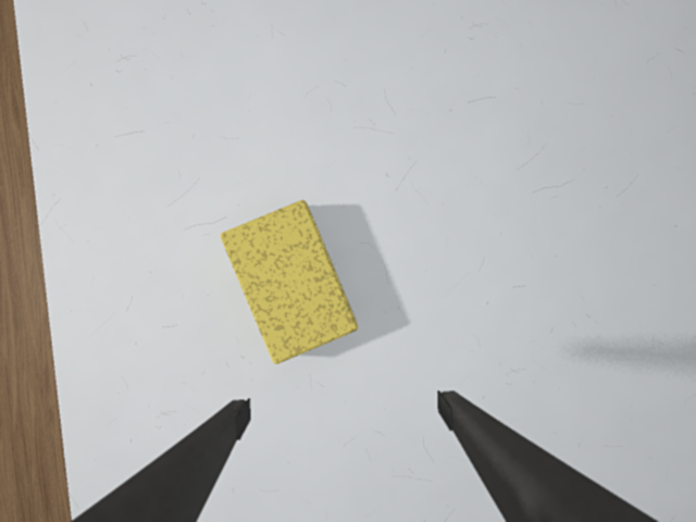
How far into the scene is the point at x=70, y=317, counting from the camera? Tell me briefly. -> Depth: 261 millimeters.
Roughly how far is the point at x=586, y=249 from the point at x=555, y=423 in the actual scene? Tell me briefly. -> It comes to 130 millimeters.
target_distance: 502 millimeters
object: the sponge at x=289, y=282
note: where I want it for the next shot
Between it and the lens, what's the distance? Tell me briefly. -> Approximately 239 millimeters.
